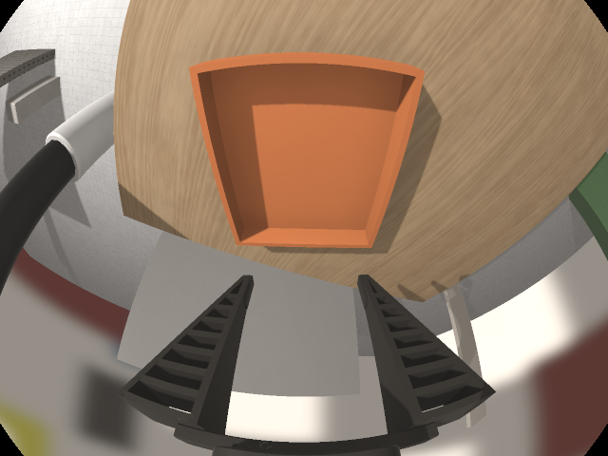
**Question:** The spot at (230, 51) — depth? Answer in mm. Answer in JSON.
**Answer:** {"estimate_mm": 139}

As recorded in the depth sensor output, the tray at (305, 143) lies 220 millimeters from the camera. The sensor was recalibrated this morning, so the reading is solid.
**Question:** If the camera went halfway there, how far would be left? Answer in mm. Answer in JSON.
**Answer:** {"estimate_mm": 110}

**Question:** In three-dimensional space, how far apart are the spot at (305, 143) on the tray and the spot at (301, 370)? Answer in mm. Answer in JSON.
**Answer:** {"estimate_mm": 646}

